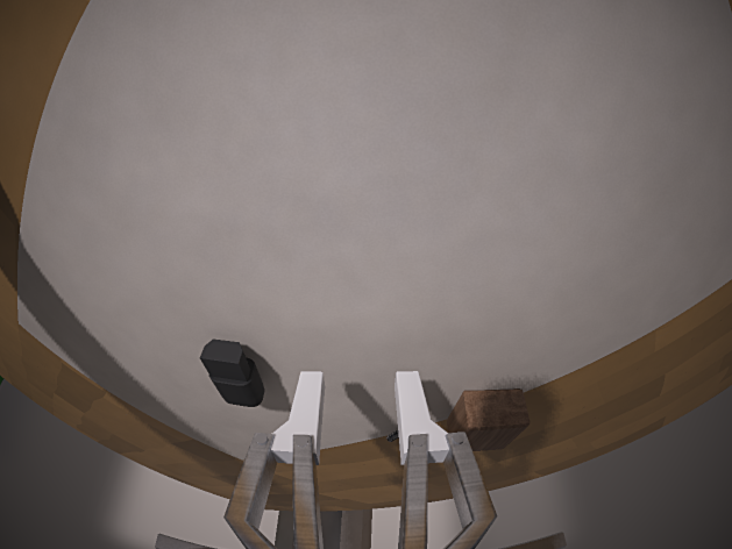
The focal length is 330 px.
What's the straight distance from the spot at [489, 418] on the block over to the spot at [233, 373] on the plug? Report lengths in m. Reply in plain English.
approx 0.14 meters
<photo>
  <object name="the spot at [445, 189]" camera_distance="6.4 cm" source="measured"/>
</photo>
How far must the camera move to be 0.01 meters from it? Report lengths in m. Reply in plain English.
It works out to 0.054 meters.
